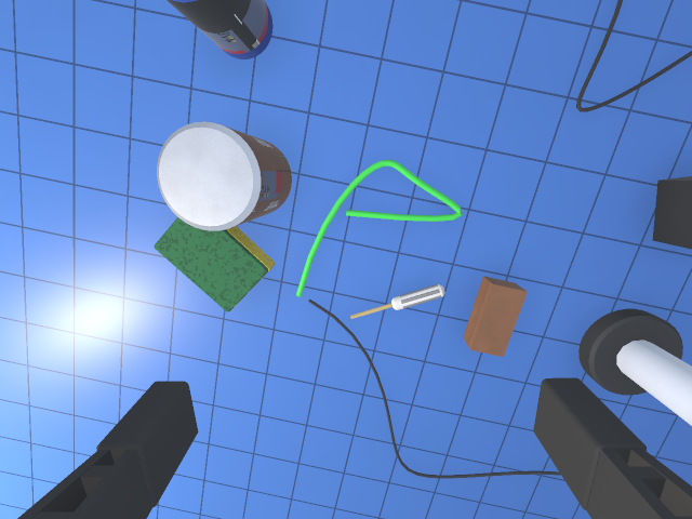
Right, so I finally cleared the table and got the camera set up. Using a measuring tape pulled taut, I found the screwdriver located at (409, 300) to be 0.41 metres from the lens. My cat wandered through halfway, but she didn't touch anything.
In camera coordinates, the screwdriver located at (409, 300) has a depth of 0.41 metres.
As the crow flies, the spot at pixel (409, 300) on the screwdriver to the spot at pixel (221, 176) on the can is 0.253 metres.
